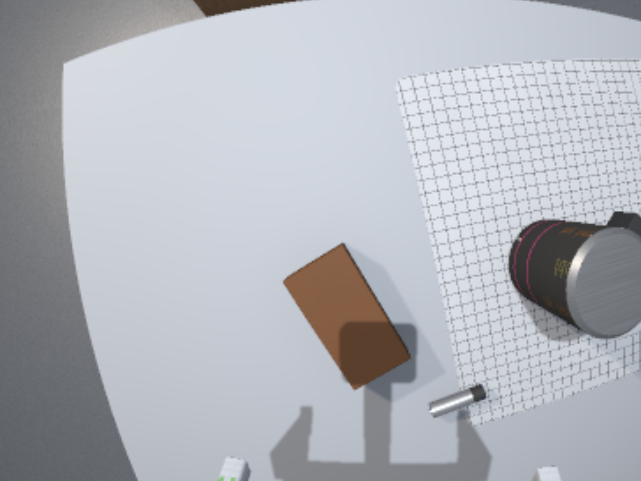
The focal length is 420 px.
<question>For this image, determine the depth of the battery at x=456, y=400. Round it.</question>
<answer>about 0.32 m</answer>
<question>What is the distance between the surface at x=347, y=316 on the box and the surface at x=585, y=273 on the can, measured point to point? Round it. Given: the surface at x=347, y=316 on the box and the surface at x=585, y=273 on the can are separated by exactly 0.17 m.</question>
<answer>0.17 m</answer>
